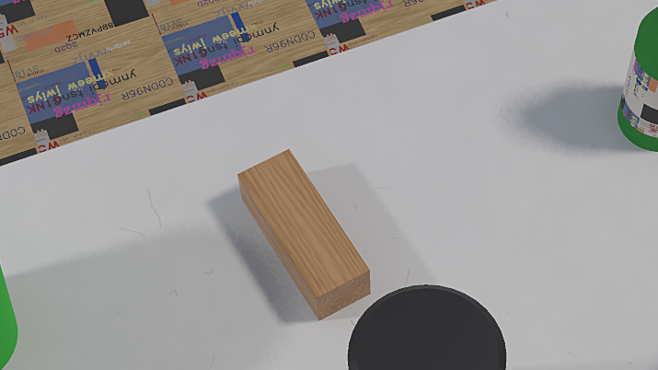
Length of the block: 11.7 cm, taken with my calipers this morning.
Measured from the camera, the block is 93.8 cm away.
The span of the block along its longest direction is 11.7 cm.
